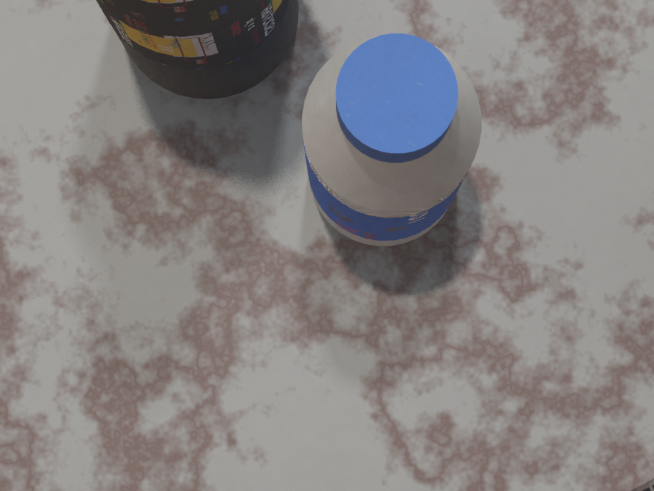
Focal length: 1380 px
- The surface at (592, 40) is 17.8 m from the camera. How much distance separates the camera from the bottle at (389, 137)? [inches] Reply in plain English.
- The bottle at (389, 137) sits about 13.2 inches away.
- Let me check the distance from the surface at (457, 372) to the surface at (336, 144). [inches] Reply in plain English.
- Estimated: 4.5 inches.
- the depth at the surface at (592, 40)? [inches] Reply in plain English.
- That 17.8 m doesn't fit this picture. I'd estimate 17.8 inches.
